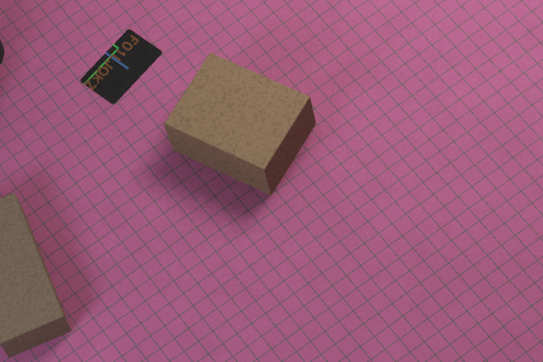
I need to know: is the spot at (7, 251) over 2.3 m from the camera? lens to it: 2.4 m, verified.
Yes.
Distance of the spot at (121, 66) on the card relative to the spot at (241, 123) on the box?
It comes to 0.2 m.
